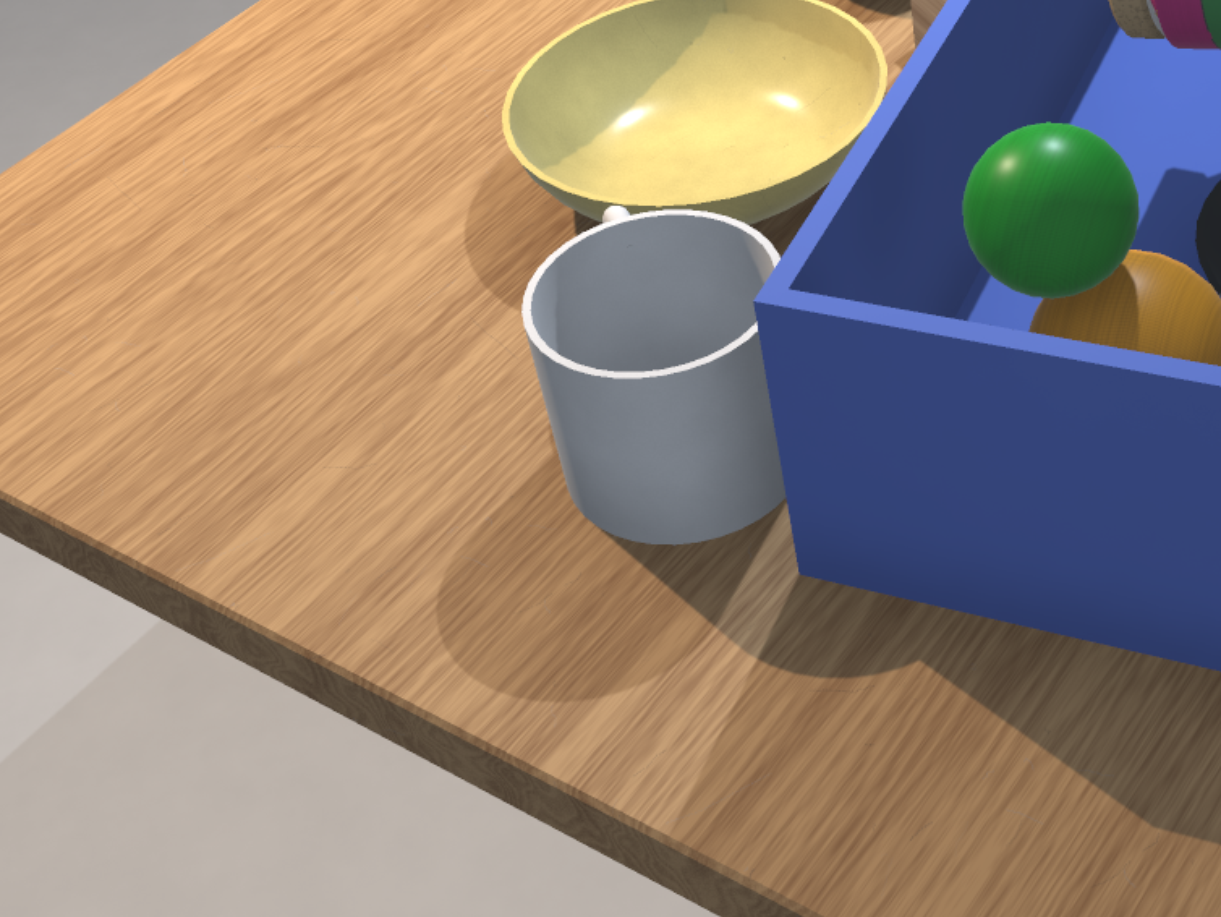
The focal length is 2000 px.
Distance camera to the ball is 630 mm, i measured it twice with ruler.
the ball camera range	630 mm
